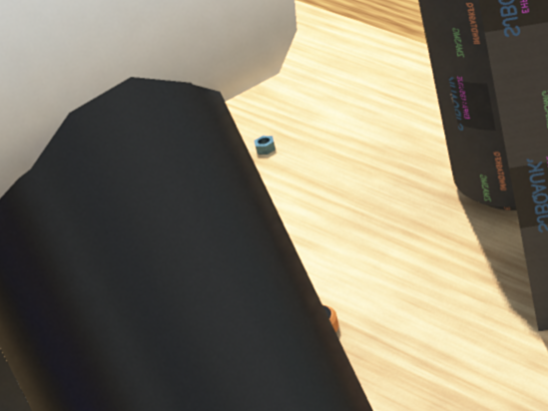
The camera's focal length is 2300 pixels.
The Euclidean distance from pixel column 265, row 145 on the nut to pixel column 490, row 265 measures 16.3 centimetres.
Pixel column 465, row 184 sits 104.3 centimetres from the camera.
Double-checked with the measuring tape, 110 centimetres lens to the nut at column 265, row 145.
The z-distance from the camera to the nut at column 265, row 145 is 110 centimetres.
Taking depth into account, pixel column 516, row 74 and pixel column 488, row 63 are 9.8 centimetres apart.
